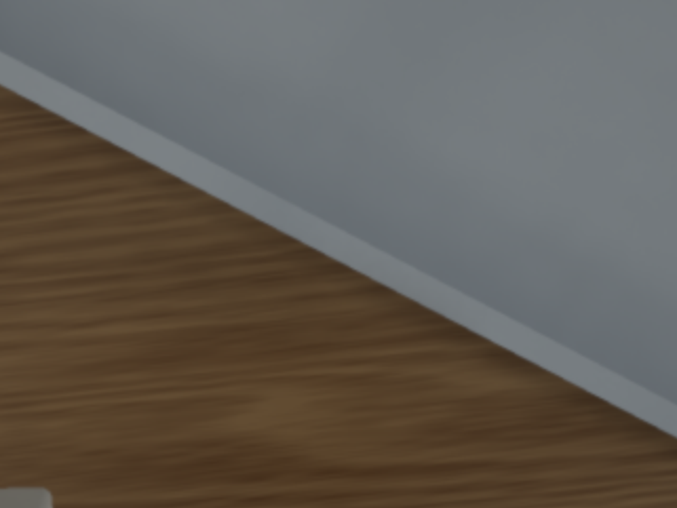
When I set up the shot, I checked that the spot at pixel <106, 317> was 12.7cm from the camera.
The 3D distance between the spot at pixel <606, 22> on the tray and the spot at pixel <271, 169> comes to 4.2cm.
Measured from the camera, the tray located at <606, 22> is 12.9cm away.
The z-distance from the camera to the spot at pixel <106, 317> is 12.7cm.
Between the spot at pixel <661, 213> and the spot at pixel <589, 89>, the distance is 1.7cm.
